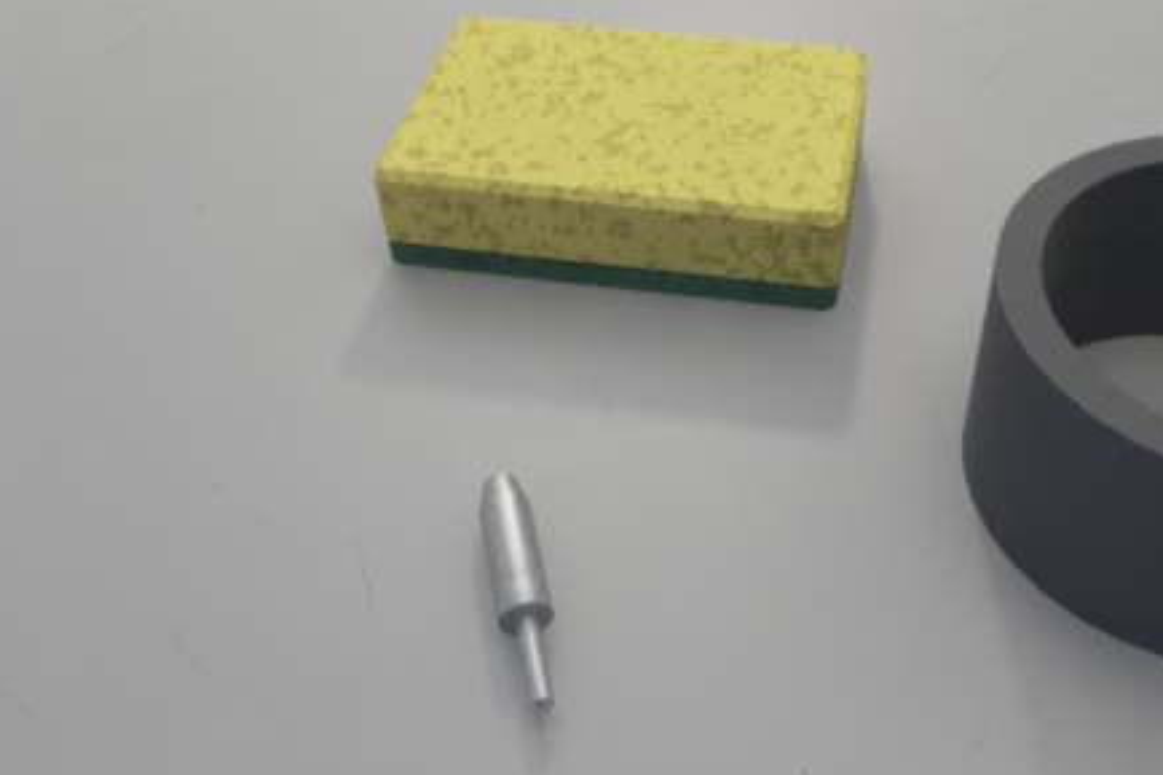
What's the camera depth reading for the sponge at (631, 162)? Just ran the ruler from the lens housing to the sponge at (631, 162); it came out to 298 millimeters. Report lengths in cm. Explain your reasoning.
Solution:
Depth ≈ 29.8 cm (as stated)
There's nothing to calculate: the depth is 29.8 cm.
